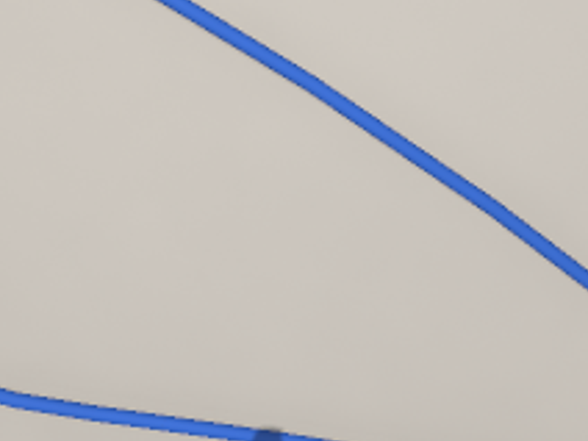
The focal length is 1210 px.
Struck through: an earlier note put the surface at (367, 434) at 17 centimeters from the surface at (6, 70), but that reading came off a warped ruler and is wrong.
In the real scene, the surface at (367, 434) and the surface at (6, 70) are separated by 11 centimeters, point to point.
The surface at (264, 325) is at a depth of 27 centimeters.
